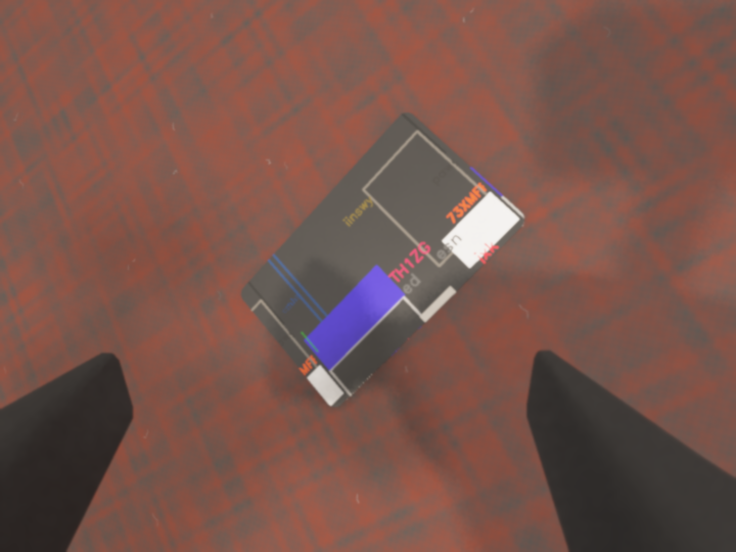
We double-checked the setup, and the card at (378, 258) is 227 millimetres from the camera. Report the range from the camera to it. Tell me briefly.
That's 227 millimetres.

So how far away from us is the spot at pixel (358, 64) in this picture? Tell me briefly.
The camera is 238 millimetres from the spot at pixel (358, 64).

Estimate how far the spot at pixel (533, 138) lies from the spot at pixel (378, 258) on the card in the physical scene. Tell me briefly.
80 millimetres

